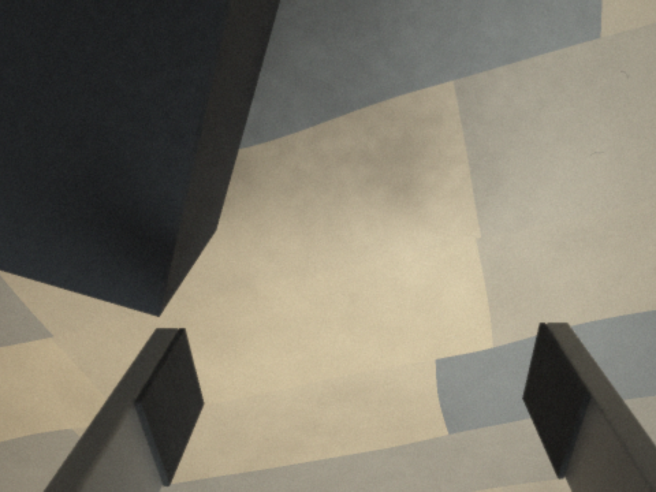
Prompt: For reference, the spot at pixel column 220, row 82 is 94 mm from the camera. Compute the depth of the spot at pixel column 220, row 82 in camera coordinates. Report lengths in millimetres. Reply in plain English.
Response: You said it's 94 mm.

